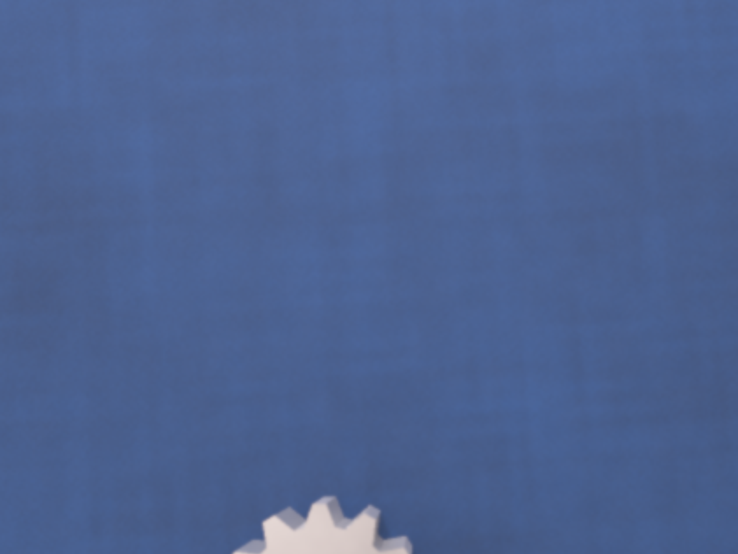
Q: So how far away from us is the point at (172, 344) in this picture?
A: 17.7 cm
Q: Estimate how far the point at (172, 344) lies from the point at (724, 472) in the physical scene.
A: 11.7 cm
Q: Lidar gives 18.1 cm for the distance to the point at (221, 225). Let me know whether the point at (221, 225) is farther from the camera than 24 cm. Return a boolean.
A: false
